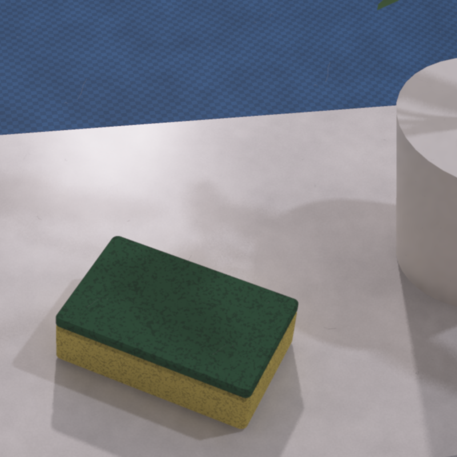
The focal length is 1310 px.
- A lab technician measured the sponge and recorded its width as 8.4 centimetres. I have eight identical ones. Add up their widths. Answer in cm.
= 67.2
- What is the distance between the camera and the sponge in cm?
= 74.4
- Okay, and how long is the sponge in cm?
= 12.5
